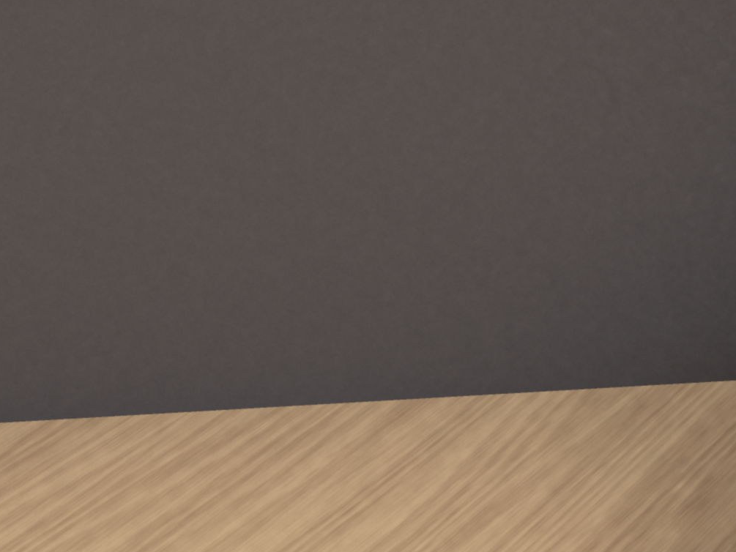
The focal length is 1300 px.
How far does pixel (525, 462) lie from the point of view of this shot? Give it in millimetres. Roughly 449 millimeters.
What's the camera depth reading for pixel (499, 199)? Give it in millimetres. Roughly 397 millimeters.
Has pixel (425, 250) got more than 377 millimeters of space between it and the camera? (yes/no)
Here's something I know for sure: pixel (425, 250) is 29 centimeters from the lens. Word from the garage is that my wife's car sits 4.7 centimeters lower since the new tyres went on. No.
